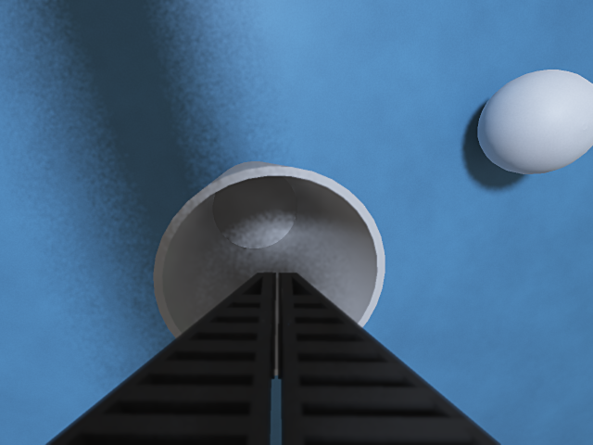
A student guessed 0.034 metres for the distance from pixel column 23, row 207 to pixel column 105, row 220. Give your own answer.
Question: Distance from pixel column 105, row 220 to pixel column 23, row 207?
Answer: 0.045 metres

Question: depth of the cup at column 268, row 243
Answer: 0.219 metres

